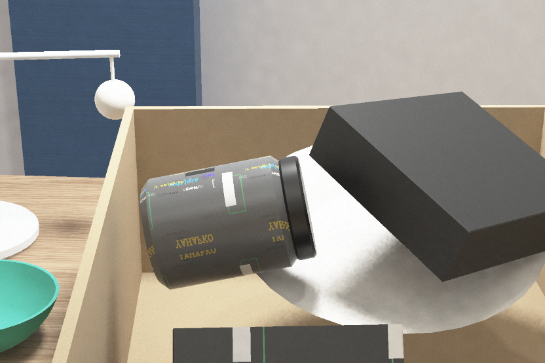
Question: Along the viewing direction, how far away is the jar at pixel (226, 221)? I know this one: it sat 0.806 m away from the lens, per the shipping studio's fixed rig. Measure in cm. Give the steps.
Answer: Depth ≈ 80.6 cm (your figure)
So the depth is 80.6 cm.
